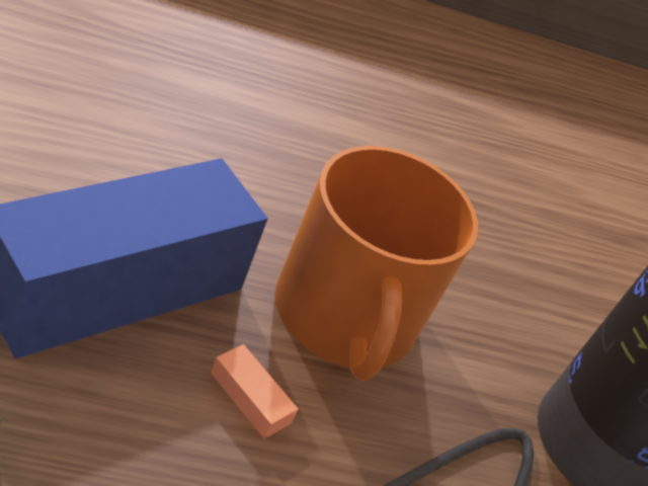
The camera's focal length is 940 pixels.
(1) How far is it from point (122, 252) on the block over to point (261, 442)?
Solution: 4.8 in.
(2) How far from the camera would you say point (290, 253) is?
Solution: 21.2 in.
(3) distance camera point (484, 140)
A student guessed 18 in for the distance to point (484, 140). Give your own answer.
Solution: 29.2 in.
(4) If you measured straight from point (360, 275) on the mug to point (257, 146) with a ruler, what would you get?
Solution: 7.6 in.
